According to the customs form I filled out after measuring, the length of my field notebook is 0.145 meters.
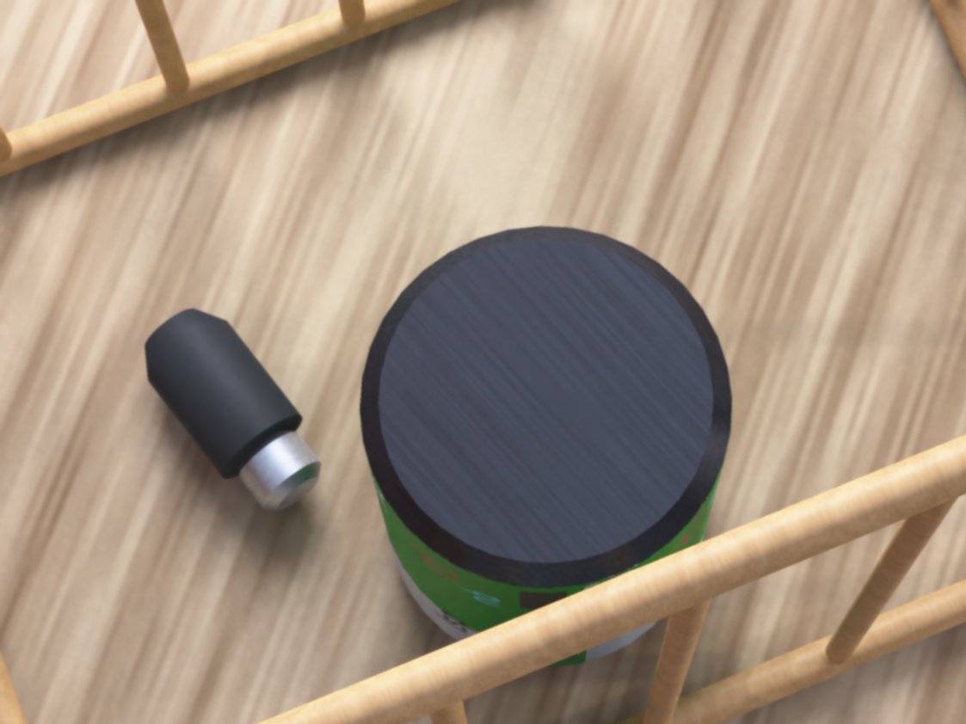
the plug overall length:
0.052 meters
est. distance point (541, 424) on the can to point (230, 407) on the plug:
0.115 meters
